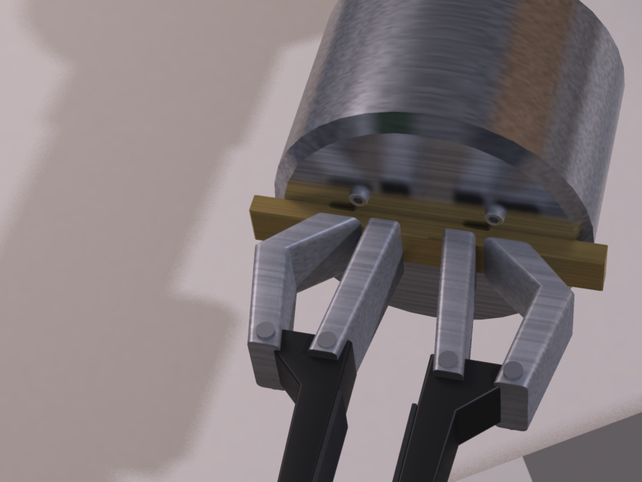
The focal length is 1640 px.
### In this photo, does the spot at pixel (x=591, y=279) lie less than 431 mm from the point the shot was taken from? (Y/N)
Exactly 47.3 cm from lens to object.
N

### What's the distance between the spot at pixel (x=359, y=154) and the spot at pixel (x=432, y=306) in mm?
73 mm

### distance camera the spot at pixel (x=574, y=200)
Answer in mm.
462 mm

